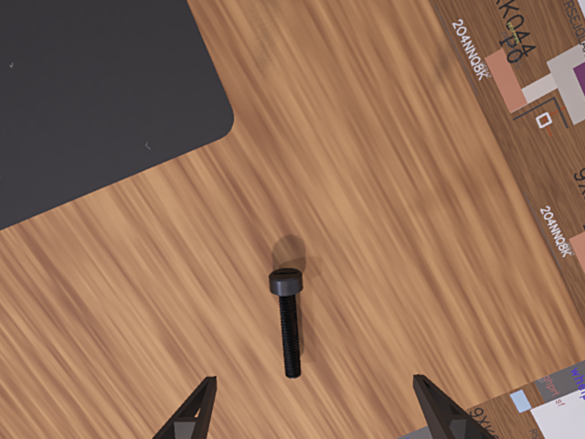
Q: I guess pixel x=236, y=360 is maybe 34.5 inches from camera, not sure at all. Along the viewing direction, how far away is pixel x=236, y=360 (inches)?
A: 11.2
